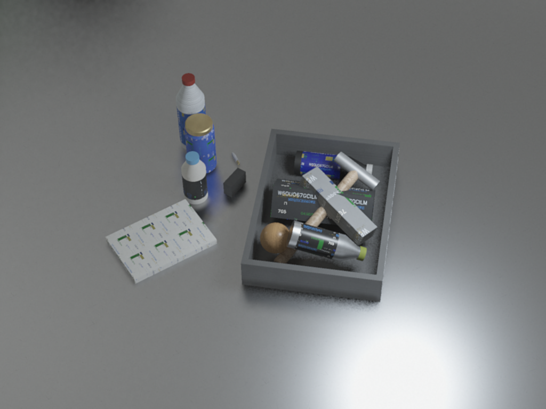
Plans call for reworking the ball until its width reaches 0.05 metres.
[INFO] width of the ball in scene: 0.06 metres
